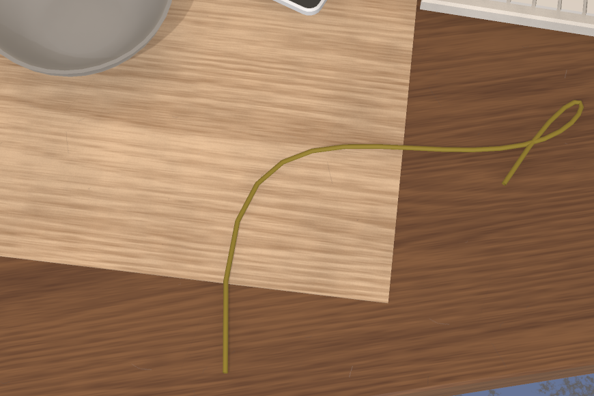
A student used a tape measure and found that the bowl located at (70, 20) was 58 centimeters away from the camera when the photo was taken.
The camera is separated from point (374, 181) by 54.2 centimeters.
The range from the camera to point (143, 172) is 54.4 centimeters.
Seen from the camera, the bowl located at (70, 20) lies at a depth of 58 centimeters.
